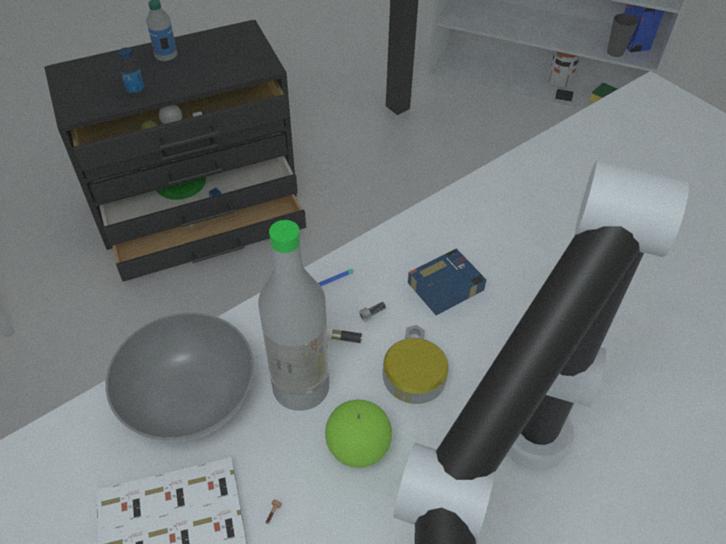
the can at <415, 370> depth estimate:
92.1 centimeters
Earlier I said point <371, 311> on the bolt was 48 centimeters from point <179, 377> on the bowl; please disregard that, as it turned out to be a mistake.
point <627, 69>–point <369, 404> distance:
204.4 centimeters
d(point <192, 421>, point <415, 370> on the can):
29.3 centimeters
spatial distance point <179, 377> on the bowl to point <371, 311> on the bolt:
27.8 centimeters
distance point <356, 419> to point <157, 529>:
25.7 centimeters
